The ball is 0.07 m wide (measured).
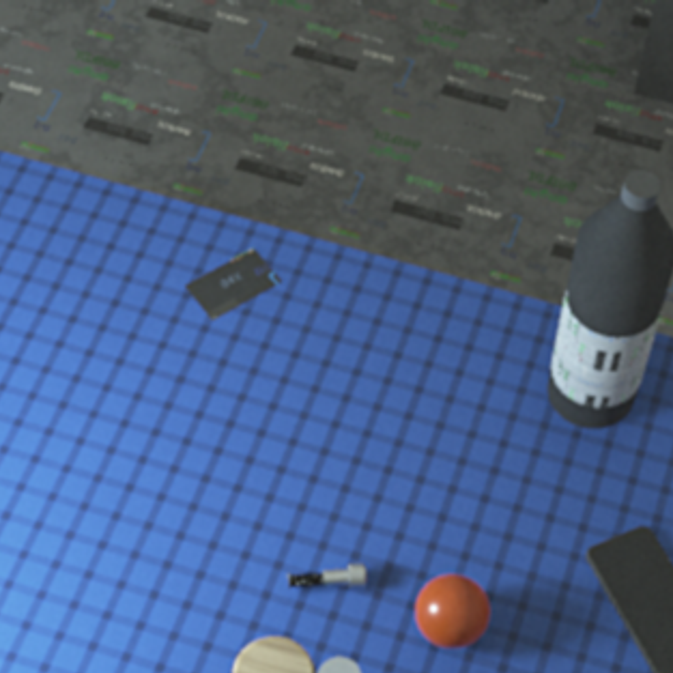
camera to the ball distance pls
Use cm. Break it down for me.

Actual size ≈ 7.0 cm, as given
Edge pixels: (426, 585), (478, 637)
Size in pixels = √((478 - 426)² + (637 - 585)²) = 74 px
Focal length ≈ 1530 px
Depth = focal length · actual size / size in pixels = 1530 · 7.0 / 74 = 144.7 cm
